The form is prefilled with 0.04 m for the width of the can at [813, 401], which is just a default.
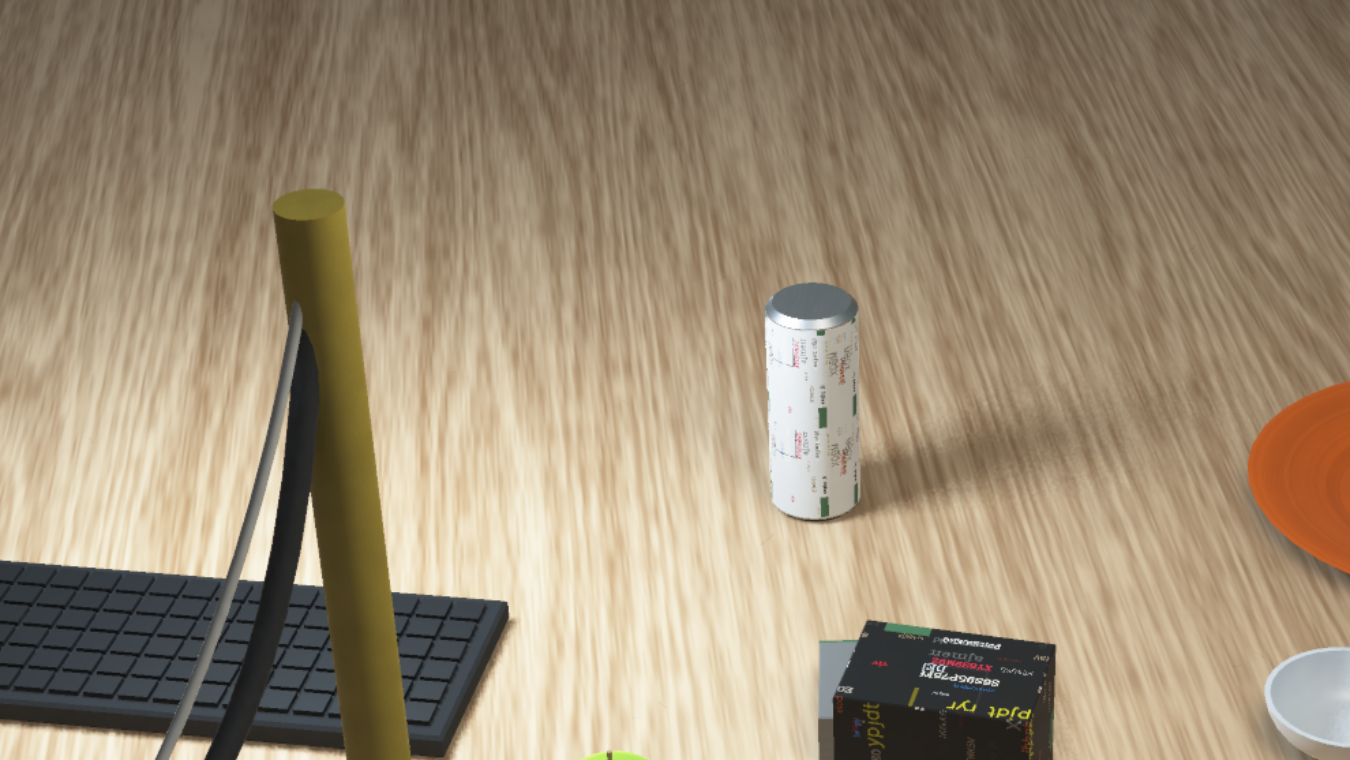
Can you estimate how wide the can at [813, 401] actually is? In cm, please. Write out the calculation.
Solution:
Depth ≈ 165.4 cm
Opposite edges: (767, 402), (857, 401)
Apparent span = √((857 - 767)² + (402 - 401)²) = 90 px
Focal length ≈ 2890 px
True span = depth × apparent span / focal length = 165.4 × 90 / 2890 = 5.2 cm
